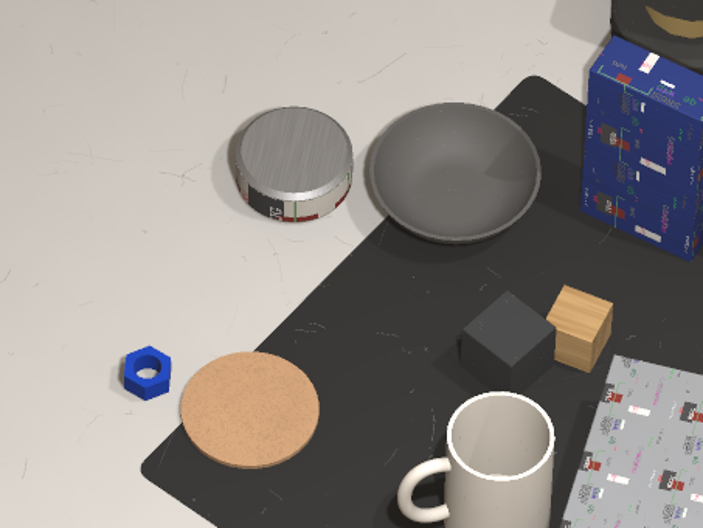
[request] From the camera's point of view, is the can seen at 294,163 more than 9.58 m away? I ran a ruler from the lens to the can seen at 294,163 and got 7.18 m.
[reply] nope
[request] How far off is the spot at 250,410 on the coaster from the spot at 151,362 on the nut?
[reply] 0.11 m
